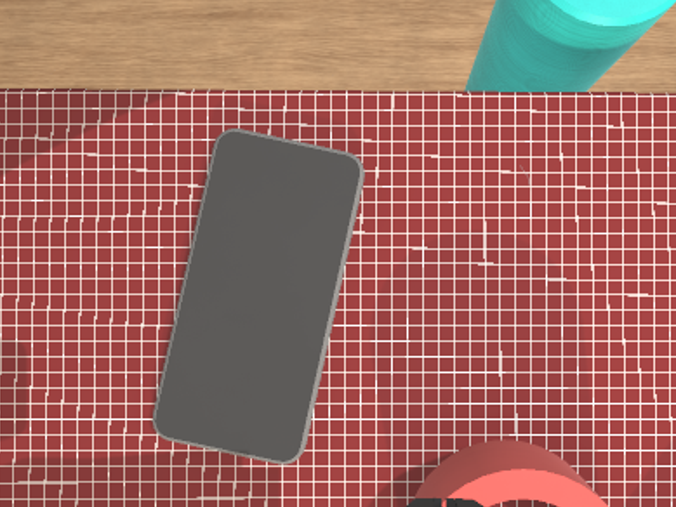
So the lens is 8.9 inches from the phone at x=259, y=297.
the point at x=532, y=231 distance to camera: 8.8 inches
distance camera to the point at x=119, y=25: 29.4 inches
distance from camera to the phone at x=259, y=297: 8.9 inches
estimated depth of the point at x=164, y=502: 9.2 inches
